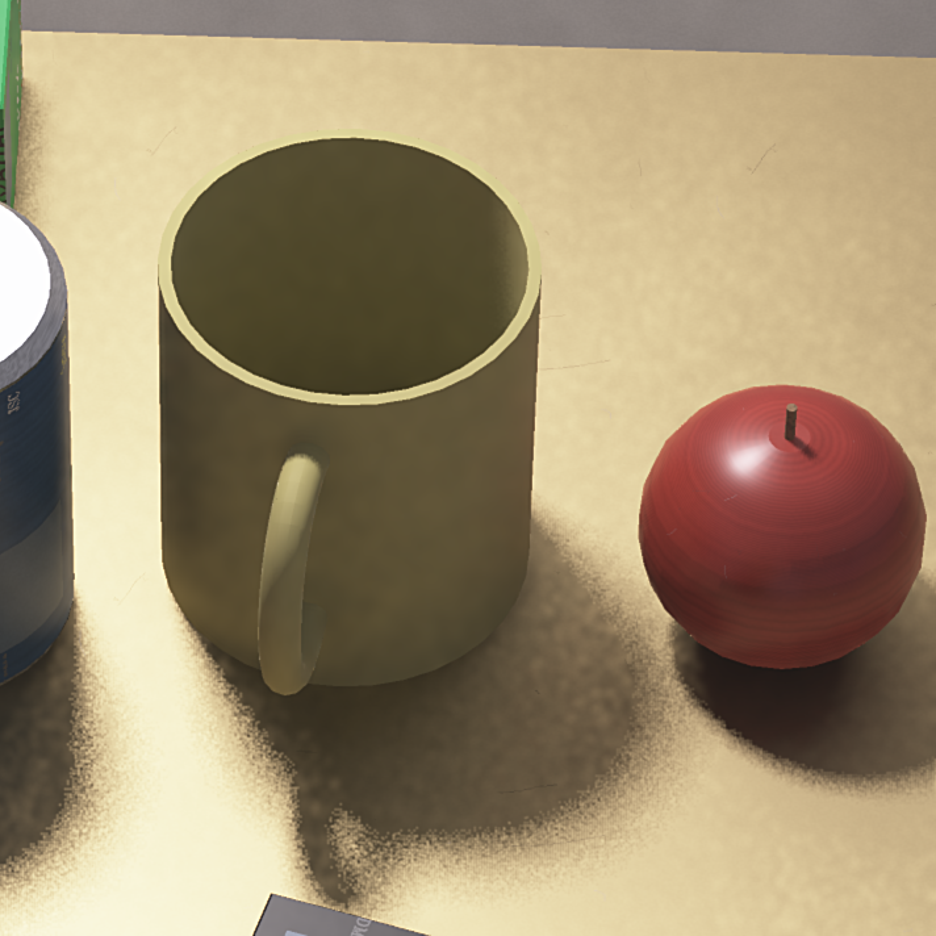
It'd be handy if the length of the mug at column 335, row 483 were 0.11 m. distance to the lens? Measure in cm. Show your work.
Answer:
Physical span ≈ 13.3 cm
Edge pixels: (349, 129), (349, 685)
Span in the image = 685 - 129 = 556 px
Focal length ≈ 7300 px
Distance = focal length * physical span / span in the image = 7300 * 13.3 / 556 = 174.6 cm
